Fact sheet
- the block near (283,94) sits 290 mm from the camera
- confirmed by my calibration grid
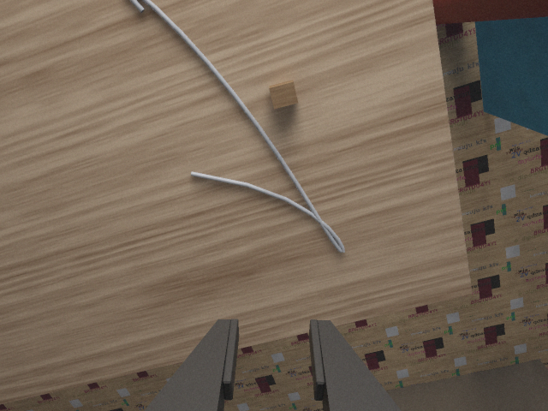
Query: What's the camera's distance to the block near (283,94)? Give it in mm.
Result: 290 mm
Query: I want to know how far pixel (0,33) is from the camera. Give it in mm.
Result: 290 mm
